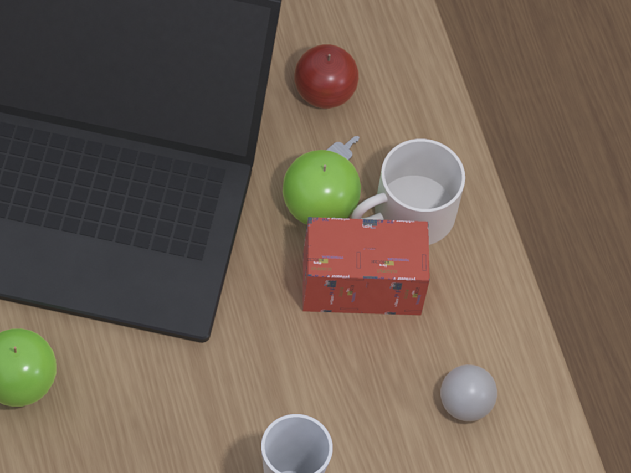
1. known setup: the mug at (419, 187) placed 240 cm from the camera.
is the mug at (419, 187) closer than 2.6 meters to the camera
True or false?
True
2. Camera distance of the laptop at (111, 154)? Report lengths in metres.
Approximately 2.38 meters
